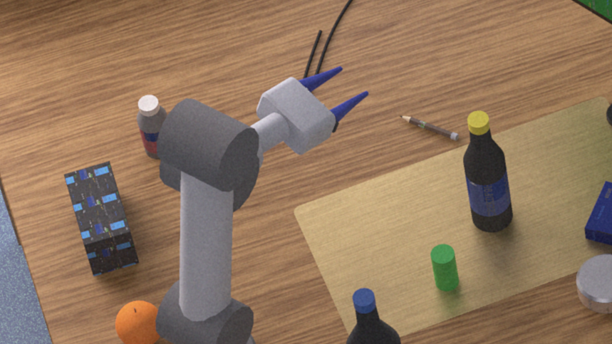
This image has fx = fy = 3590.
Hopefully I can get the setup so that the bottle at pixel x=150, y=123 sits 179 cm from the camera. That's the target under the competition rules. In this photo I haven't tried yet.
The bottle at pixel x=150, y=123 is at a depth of 531 cm.
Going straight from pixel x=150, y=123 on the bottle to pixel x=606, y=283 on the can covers 73 cm.
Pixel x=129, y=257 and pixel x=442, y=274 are 47 cm apart.
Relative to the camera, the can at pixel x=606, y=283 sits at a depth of 509 cm.
